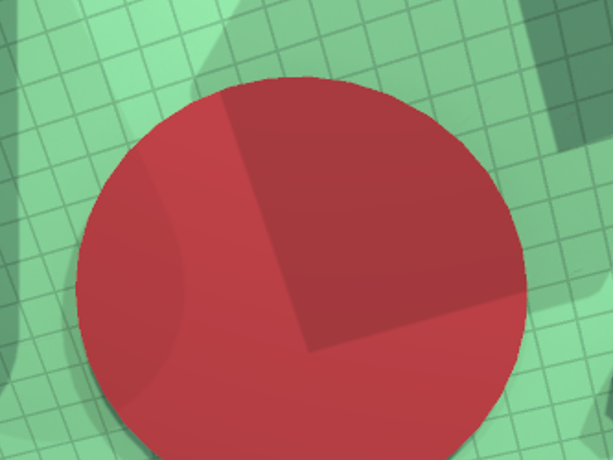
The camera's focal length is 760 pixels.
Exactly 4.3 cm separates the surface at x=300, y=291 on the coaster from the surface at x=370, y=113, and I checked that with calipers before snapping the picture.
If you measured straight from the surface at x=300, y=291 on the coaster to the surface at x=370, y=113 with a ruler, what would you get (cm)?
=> Straight line: 4.3 cm.
